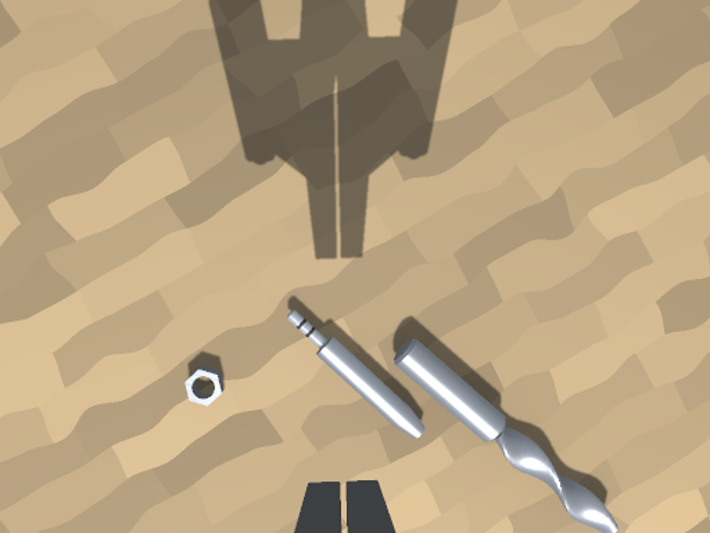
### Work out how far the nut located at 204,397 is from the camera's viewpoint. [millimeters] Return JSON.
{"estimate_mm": 179}

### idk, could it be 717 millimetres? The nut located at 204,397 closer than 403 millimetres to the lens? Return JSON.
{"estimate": true}

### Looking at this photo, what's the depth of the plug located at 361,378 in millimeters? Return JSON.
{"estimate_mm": 178}

